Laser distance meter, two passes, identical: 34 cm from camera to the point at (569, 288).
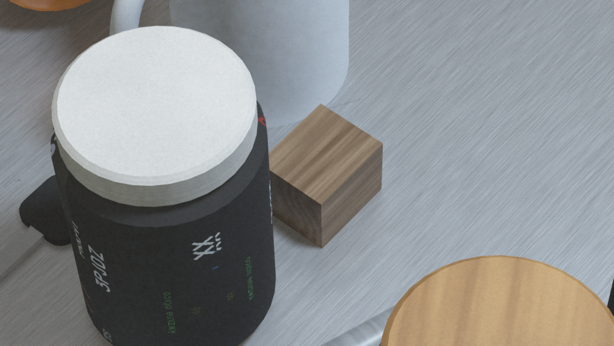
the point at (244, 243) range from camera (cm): 41
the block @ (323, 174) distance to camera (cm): 45
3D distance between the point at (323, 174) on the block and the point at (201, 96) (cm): 7
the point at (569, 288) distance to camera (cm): 34
